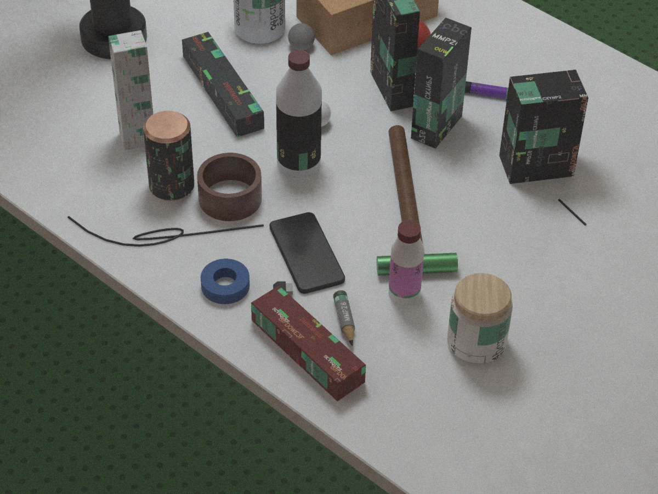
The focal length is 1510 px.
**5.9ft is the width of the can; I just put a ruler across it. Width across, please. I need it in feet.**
About 0.2ft, going by the photo. Is 5.9ft a typo?

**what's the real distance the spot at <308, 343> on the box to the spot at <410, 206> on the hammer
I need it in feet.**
1ft.

